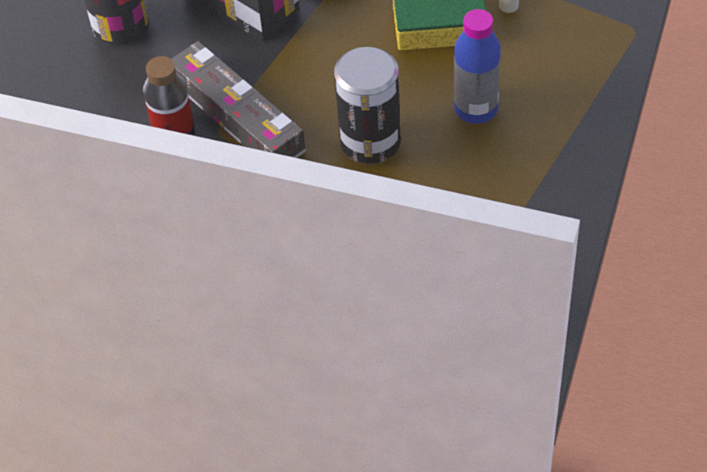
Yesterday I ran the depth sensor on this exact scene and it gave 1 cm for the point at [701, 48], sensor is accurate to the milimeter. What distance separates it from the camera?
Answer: About 286.2 cm, going by the photo. Is 1 cm a typo?
